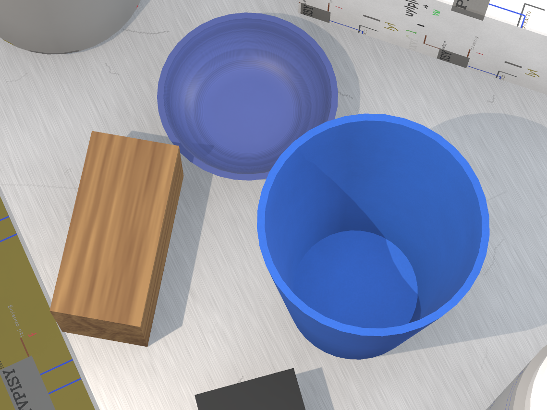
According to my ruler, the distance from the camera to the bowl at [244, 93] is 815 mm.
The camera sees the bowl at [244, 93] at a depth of 815 mm.
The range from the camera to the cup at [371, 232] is 789 mm.
